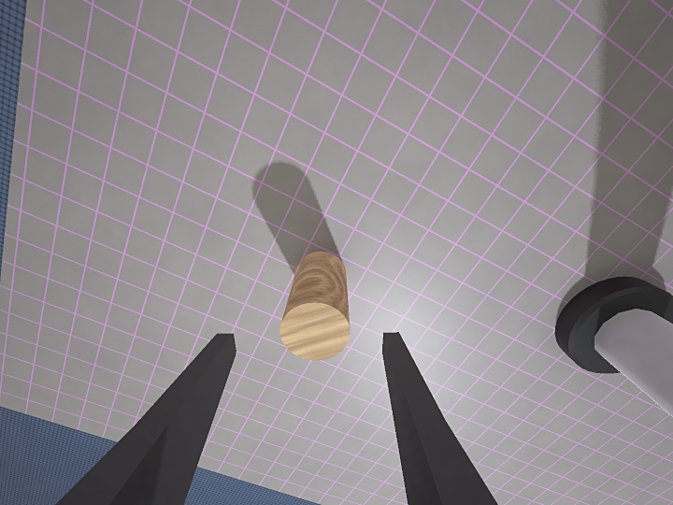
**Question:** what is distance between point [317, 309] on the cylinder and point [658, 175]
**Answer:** About 26.9 cm.

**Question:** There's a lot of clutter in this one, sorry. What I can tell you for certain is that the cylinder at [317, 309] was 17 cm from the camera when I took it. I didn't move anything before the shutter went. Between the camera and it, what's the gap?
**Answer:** That's 17 cm.

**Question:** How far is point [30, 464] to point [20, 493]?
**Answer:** Straight line: 27.5 cm.

